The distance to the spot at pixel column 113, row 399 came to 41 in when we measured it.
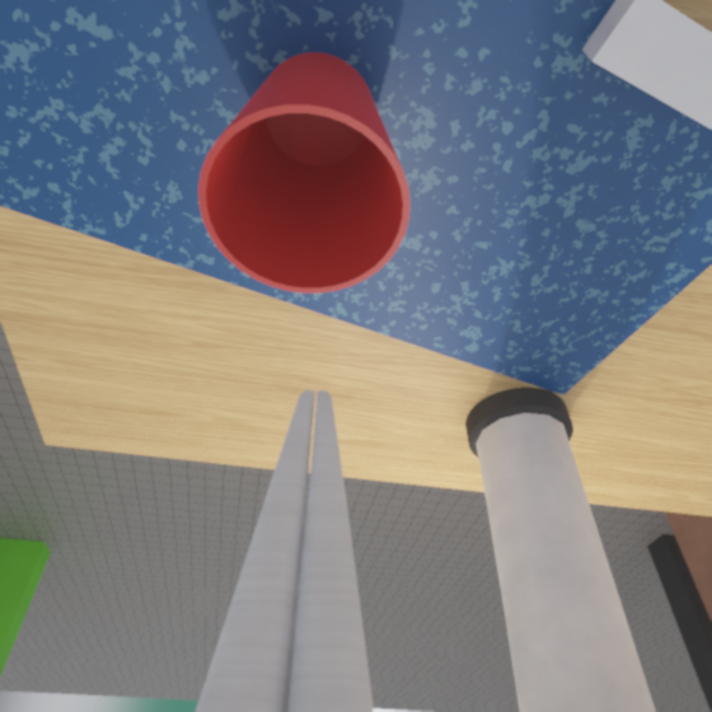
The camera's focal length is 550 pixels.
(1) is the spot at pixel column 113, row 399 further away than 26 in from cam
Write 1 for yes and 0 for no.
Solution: 1
